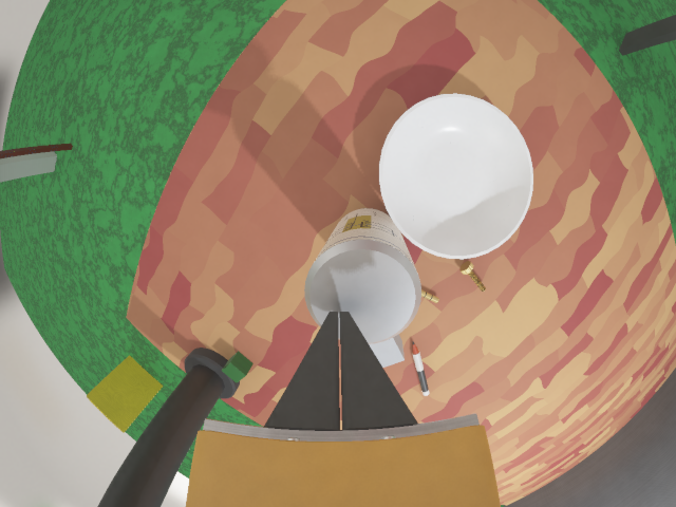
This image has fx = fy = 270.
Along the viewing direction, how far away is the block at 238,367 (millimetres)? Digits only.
304
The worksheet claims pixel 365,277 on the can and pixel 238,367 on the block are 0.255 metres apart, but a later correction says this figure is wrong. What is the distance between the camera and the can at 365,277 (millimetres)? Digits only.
138
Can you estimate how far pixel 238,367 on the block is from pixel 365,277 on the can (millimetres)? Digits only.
257
